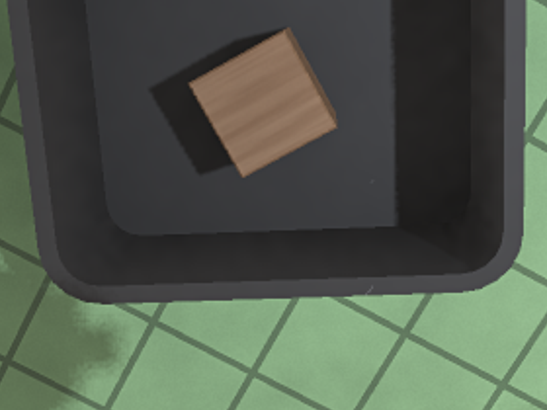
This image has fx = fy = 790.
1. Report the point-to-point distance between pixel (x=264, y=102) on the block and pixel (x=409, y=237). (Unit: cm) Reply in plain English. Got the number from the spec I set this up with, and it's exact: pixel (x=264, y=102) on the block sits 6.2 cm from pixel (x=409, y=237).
6.2 cm, as you mentioned.
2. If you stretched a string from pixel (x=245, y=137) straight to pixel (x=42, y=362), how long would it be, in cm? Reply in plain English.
It comes to 11.5 cm.
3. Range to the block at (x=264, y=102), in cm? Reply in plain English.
21.3 cm from the camera.
